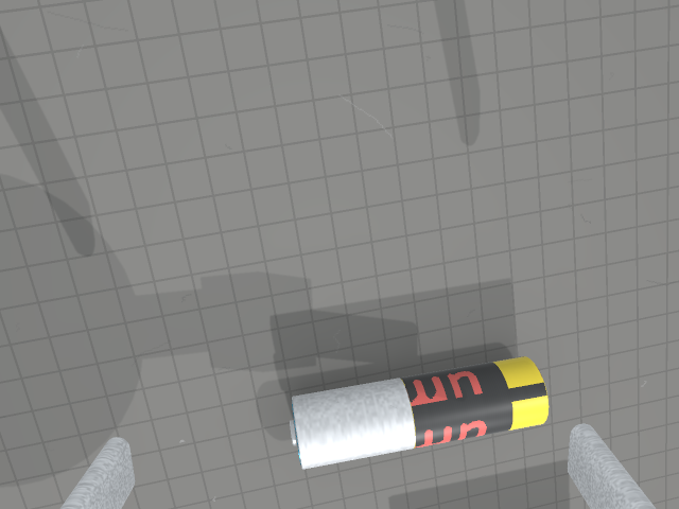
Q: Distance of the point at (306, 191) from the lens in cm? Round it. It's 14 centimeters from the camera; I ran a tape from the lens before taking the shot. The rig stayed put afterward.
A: 14 centimeters.
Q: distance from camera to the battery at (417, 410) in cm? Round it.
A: 14 centimeters.
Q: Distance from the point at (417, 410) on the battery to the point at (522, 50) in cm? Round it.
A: 10 centimeters.
